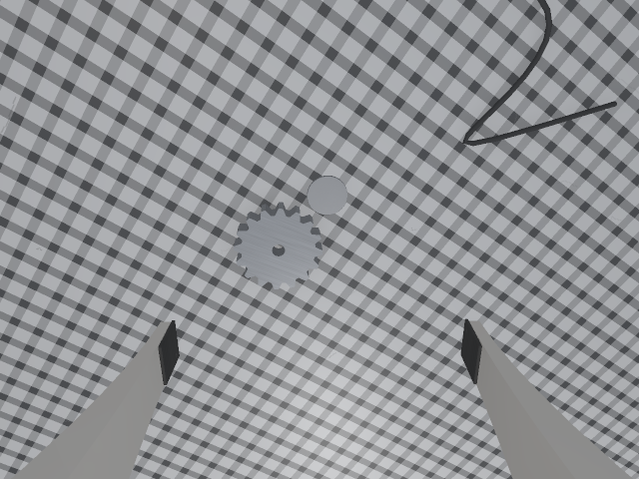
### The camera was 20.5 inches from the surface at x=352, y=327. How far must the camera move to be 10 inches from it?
It works out to 10.5 inches.

